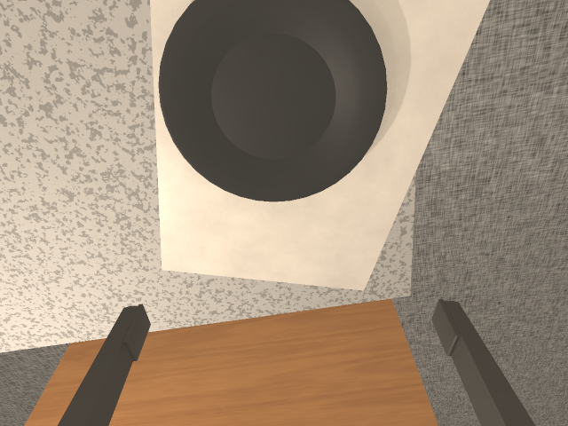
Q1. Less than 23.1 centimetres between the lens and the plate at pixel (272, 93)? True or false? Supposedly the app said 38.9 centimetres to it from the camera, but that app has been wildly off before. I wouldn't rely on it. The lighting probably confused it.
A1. false

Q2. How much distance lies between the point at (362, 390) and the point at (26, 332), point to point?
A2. Between the point at (362, 390) and the point at (26, 332), the distance is 57.4 centimetres.

